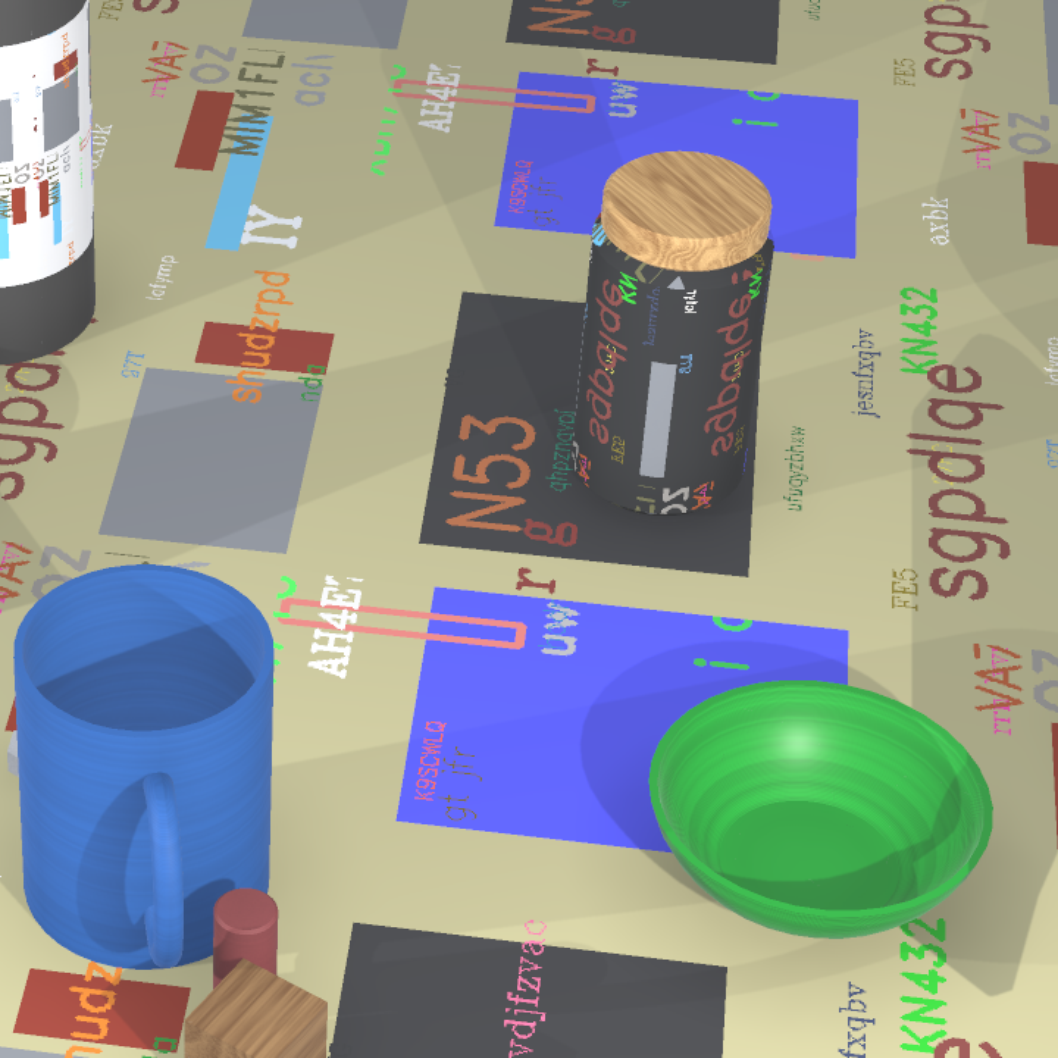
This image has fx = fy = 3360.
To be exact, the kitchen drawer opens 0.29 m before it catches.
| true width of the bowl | 0.12 m |
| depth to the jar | 1.28 m |
